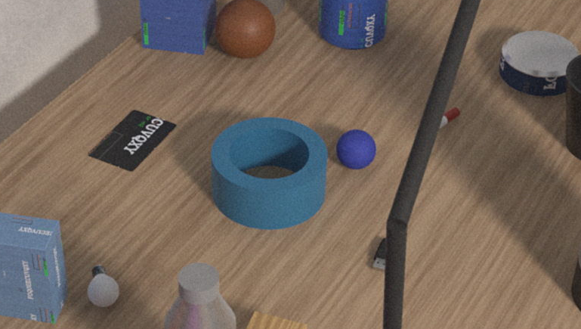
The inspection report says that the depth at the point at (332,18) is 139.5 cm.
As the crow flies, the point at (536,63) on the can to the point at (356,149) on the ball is 24.7 cm.
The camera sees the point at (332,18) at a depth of 139.5 cm.
